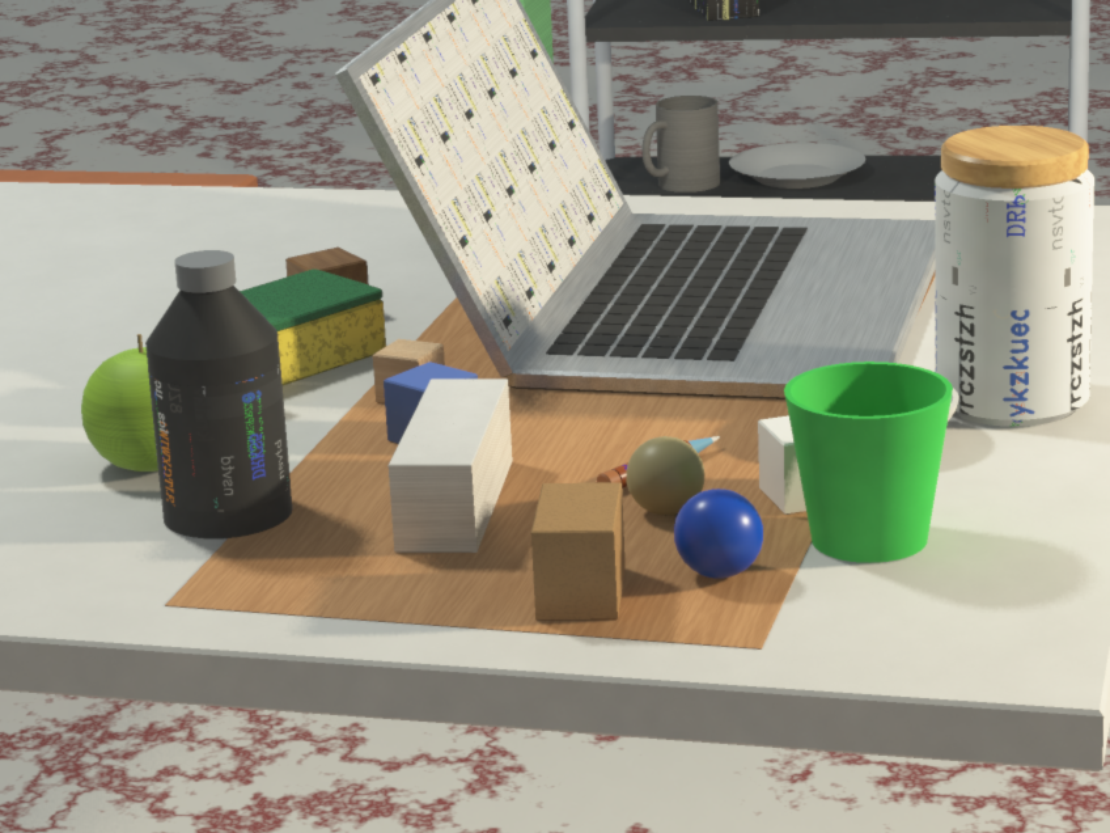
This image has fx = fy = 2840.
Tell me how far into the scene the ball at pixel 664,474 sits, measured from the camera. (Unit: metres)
1.42 meters.

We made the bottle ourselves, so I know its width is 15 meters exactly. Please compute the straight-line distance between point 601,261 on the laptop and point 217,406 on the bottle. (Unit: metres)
0.46 meters.

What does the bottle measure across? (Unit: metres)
About 0.07 meters, going by the photo. Is 15 meters a typo?

